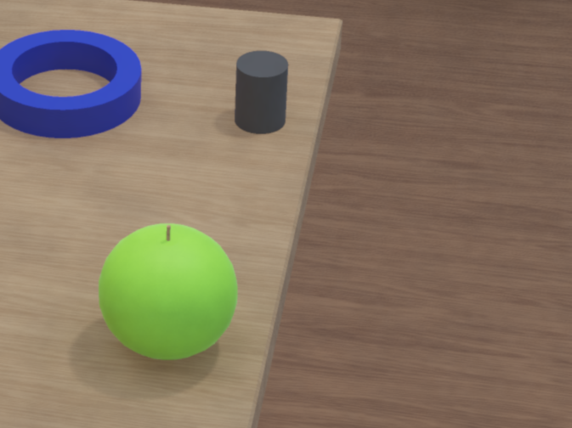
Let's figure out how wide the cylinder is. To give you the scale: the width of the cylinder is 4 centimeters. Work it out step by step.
True size ≈ 4.0 cm (from the question)
So the width is 4.0 cm.
